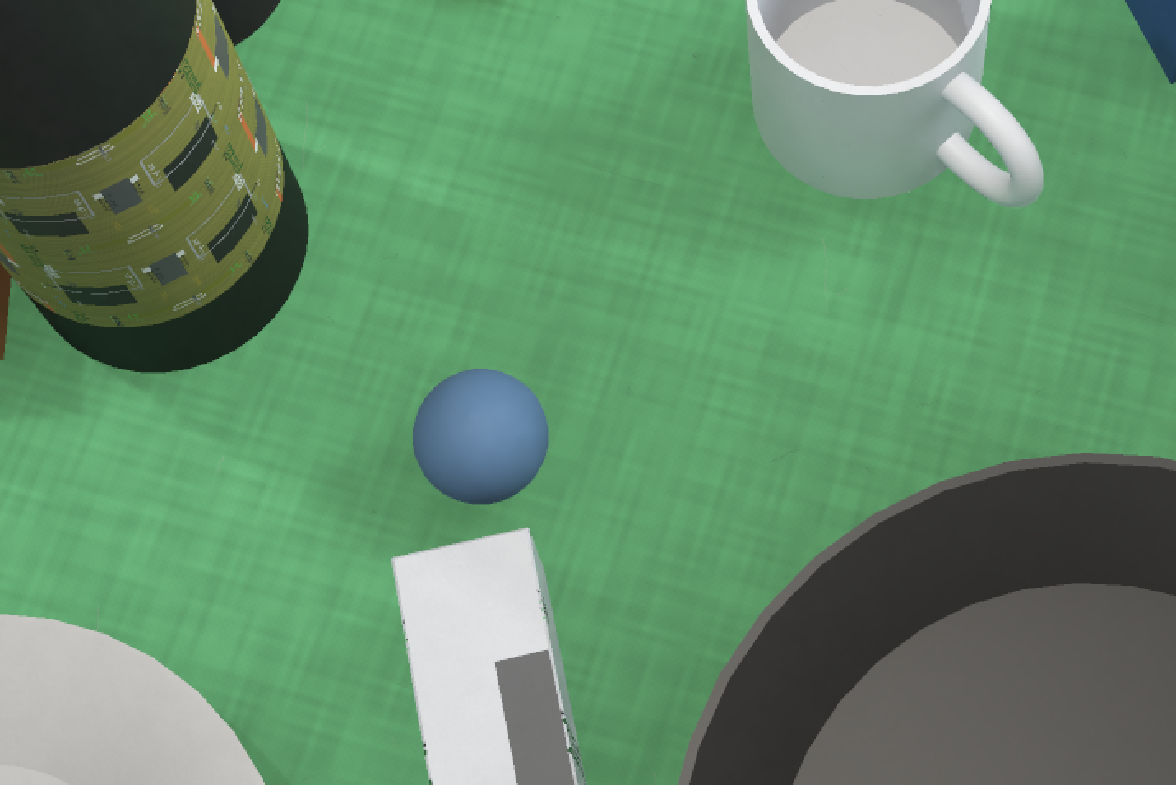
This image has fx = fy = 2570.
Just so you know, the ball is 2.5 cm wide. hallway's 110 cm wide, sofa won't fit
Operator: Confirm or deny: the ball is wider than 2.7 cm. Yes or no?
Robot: No.
